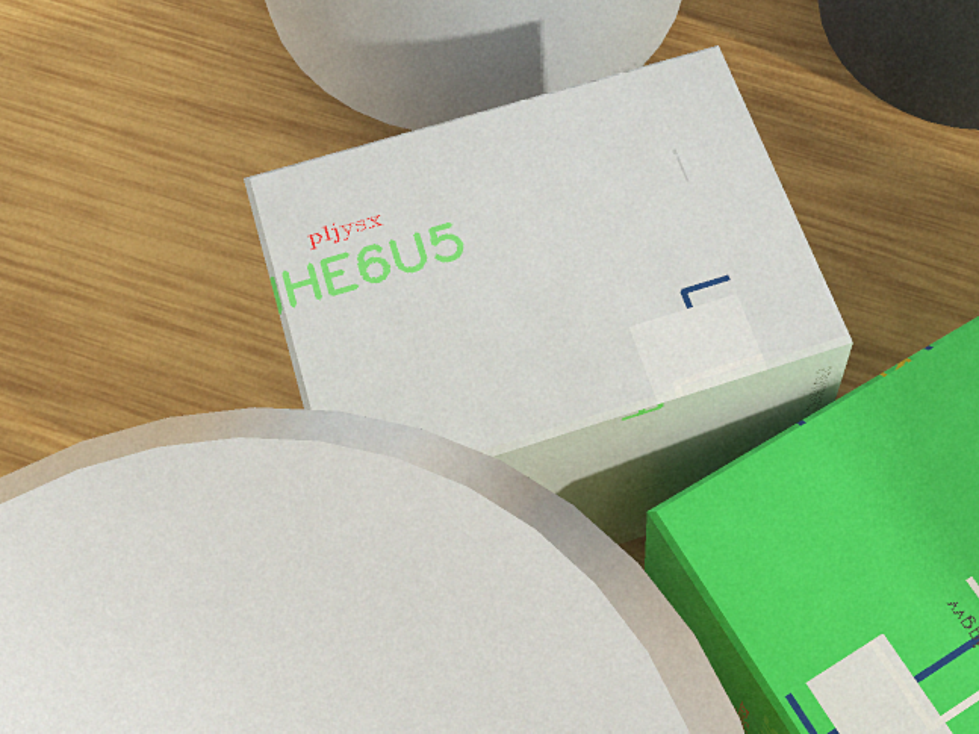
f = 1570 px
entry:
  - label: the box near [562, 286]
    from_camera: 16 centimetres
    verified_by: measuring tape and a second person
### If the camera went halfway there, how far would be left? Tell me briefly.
That comes to 8 centimetres.

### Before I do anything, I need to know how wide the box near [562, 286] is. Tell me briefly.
The width of the box near [562, 286] is 5.4 centimetres.

